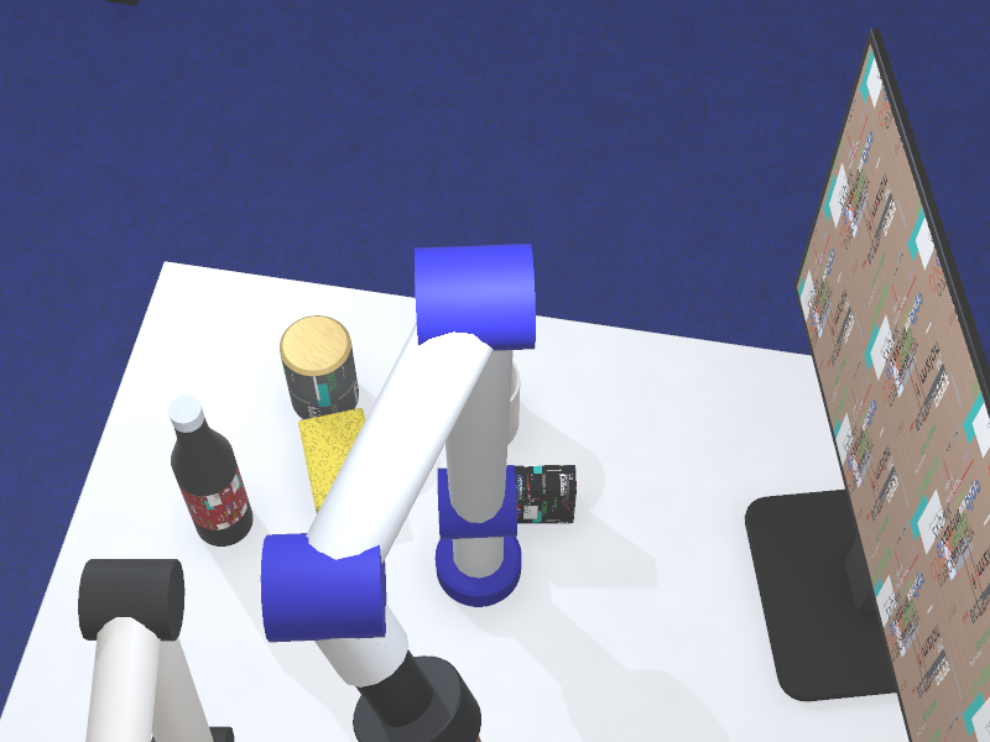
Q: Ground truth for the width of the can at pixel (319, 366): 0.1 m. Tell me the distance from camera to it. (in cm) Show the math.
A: Physical span = 10.0 cm (given)
Opposite edges: (285, 372), (353, 358)
Span in pixels = sqrt((353 - 285)^2 + (372 - 358)^2) = 69 px
Focal length: about 1490 px
Distance from the camera = focal length * physical span / span in pixels = 1490 * 10.0 / 69 = 215.9 cm
